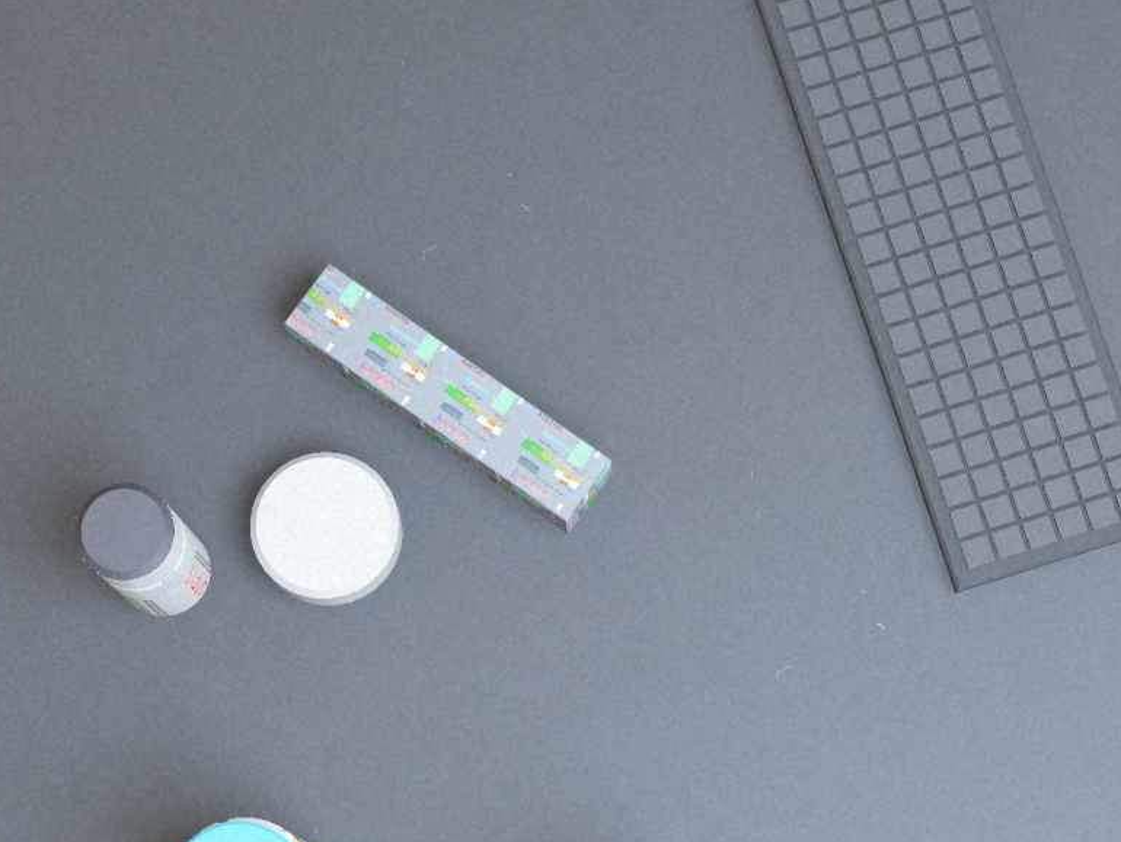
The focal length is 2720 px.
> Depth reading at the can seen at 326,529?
Roughly 5.1 ft
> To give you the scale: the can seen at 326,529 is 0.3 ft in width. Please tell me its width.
0.3 ft
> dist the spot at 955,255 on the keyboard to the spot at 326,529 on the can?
Roughly 1.4 ft
